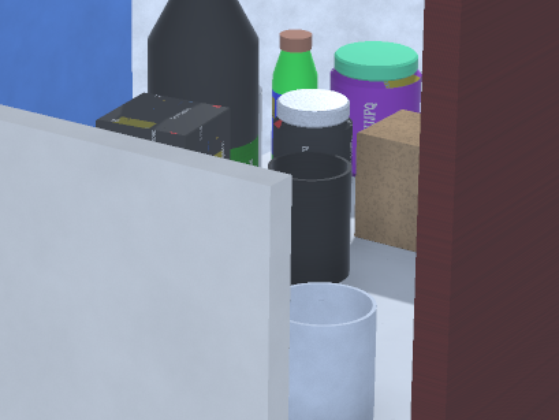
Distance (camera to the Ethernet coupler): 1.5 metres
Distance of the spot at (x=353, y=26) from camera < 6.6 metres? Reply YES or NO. YES
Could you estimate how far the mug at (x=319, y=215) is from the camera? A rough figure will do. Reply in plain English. The scene depth at the mug at (x=319, y=215) is 2.2 metres.
